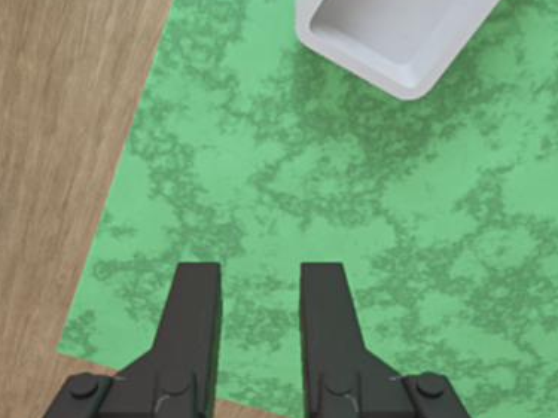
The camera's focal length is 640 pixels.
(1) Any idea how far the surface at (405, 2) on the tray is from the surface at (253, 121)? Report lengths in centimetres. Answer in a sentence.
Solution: As the crow flies, the surface at (405, 2) on the tray to the surface at (253, 121) is 12.6 cm.
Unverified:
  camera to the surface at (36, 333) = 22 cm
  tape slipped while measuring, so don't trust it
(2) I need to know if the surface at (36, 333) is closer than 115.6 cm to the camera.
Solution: No.
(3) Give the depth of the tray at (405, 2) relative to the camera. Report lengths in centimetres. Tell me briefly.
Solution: The camera depth at the tray at (405, 2) is 39 cm.
